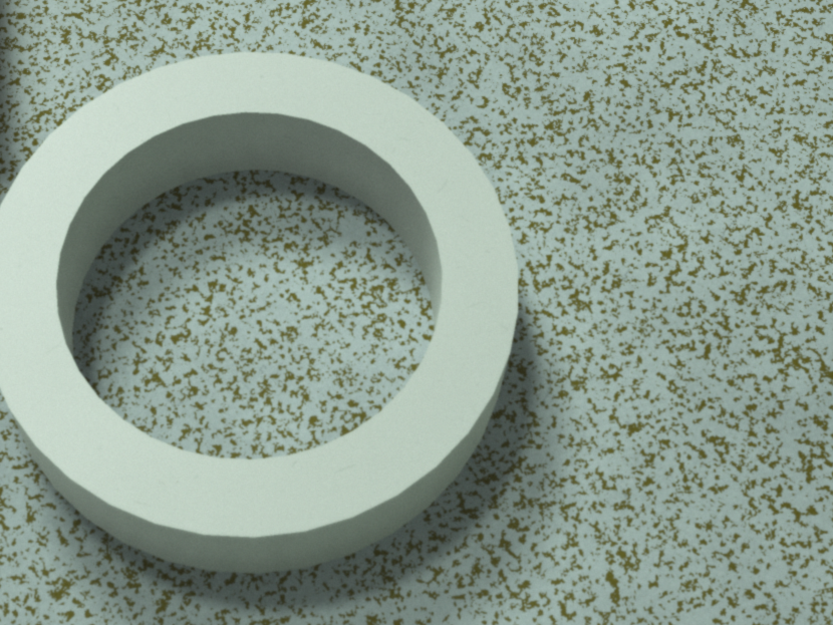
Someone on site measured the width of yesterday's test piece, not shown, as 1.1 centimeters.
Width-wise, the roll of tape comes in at 10.5 centimeters.
